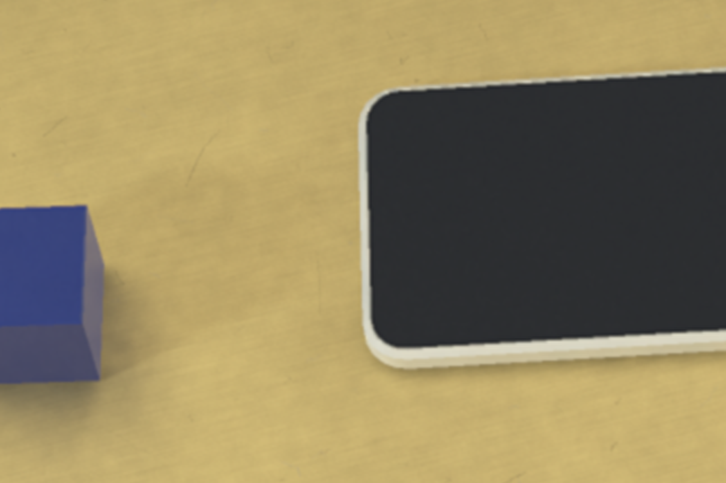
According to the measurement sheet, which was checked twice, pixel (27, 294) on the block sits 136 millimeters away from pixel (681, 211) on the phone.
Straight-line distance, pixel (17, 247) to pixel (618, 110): 130 millimeters.
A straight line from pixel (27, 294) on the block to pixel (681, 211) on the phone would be 136 millimeters long.
